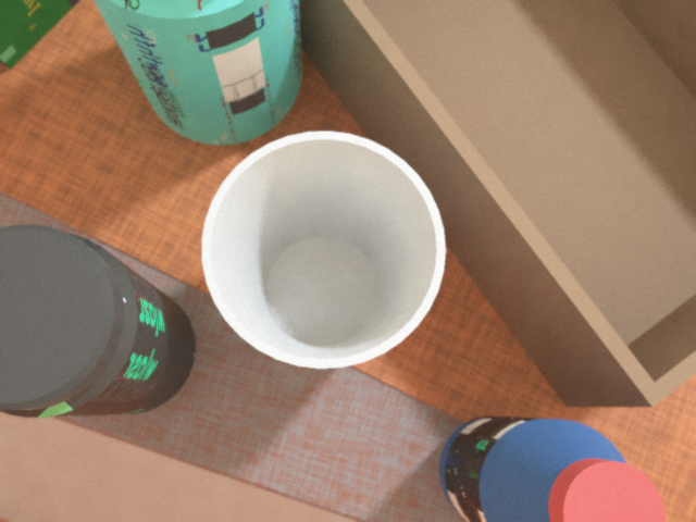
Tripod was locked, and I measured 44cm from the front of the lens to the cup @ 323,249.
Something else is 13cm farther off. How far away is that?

57cm

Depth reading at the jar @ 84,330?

25.8cm

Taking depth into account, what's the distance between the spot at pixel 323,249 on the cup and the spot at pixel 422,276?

11.9cm

